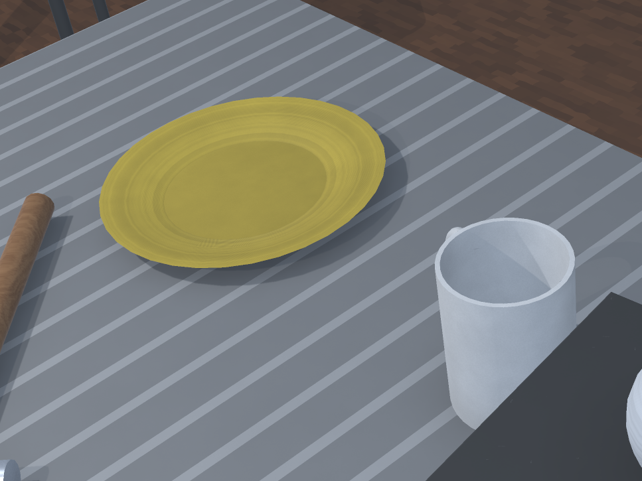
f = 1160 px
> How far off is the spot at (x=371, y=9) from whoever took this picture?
Close to 2.726 metres.
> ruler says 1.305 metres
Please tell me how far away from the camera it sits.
Based on your figure, 1.305 metres.
